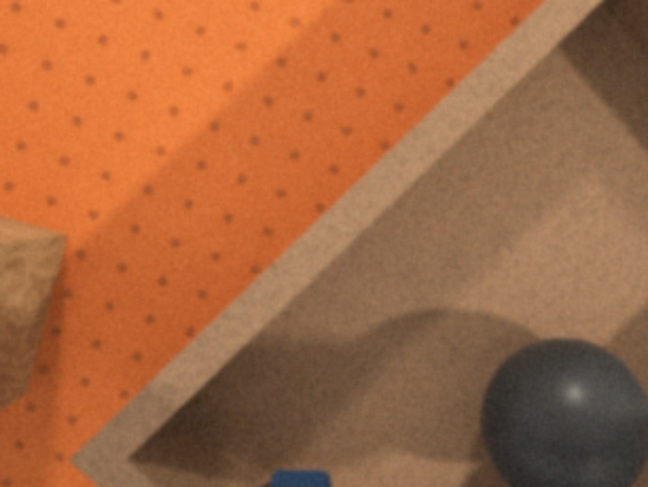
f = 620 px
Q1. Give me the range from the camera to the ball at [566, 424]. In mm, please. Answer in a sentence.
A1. The camera depth at the ball at [566, 424] is 121 millimeters.

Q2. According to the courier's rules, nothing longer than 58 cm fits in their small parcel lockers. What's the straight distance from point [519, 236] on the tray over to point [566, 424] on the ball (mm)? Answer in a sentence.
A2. The Euclidean distance from point [519, 236] on the tray to point [566, 424] on the ball measures 53 millimeters.

